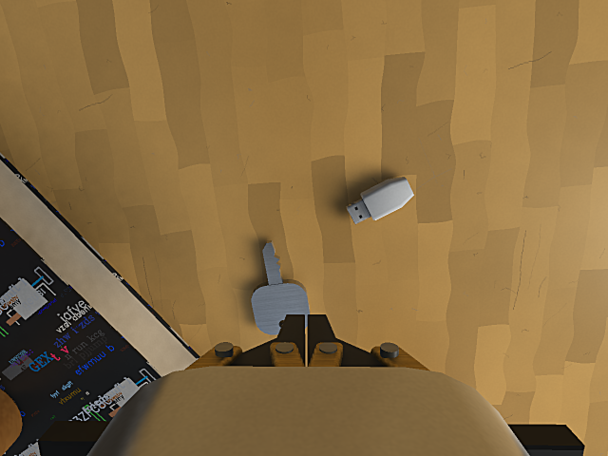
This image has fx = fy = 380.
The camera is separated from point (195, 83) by 137 mm.
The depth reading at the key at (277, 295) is 158 mm.
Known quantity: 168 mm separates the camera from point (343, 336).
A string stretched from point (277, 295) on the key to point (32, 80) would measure 123 mm.
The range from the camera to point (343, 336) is 168 mm.
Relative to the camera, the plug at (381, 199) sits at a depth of 142 mm.
